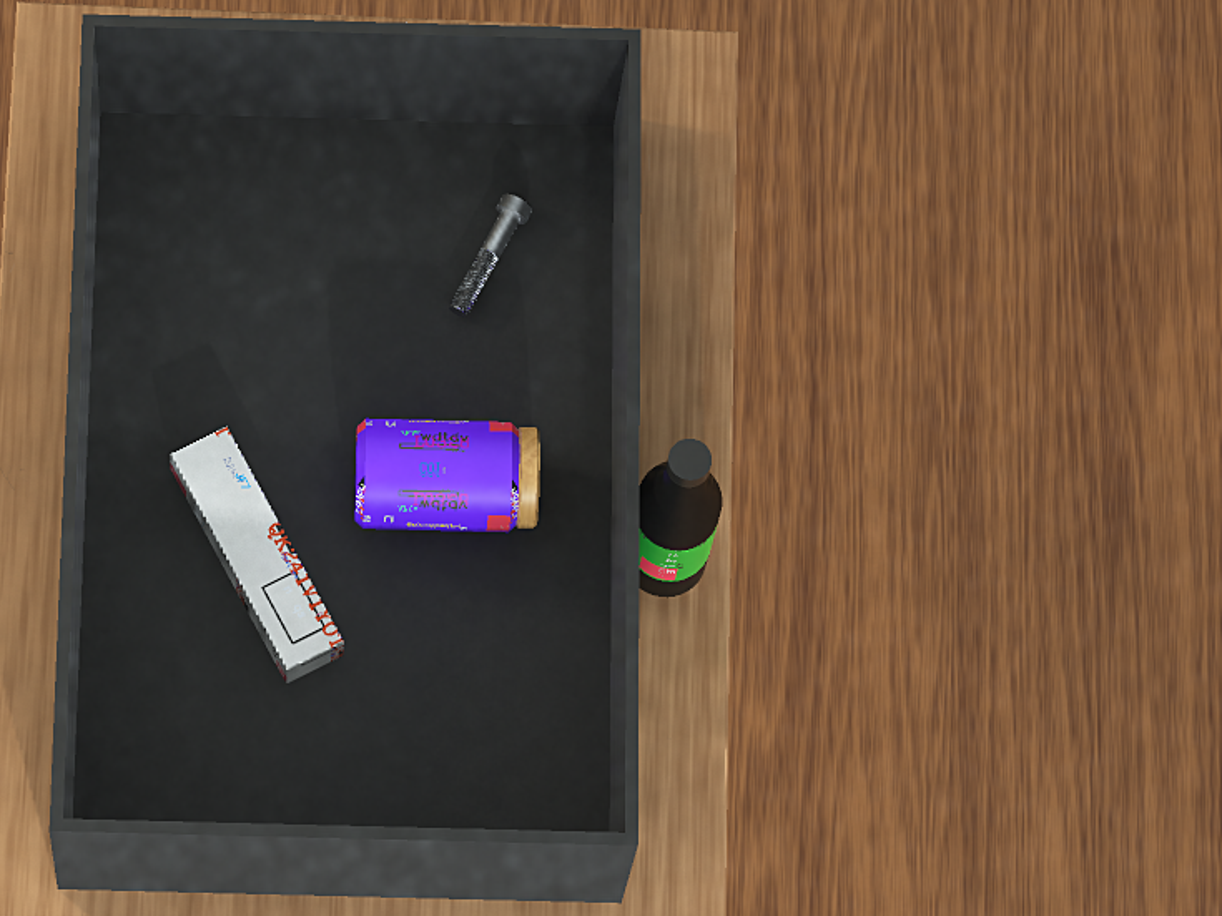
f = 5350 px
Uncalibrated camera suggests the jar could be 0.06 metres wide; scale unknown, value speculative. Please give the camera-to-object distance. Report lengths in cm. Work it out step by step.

Real size: about 7.7 cm
Edge pixels: (446, 529), (449, 421)
Size in the image = sqrt((449 - 446)^2 + (529 - 421)^2) = 108 px
Distance = focal length * real size / size in the image = 5350 * 7.7 / 108 = 381.4 cm
